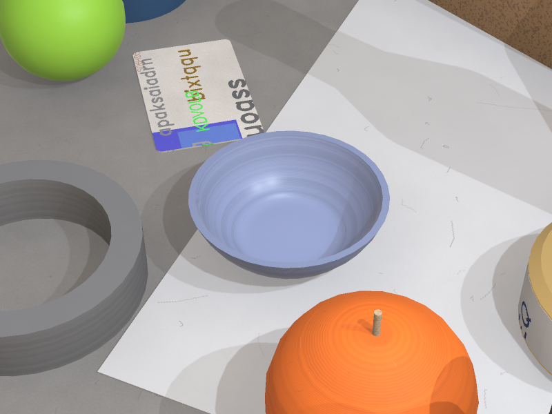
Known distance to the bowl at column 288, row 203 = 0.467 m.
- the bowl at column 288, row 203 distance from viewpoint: 0.467 m.
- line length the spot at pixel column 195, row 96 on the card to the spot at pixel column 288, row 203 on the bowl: 0.098 m.
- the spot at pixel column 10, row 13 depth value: 0.507 m.
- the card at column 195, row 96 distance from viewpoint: 0.532 m.
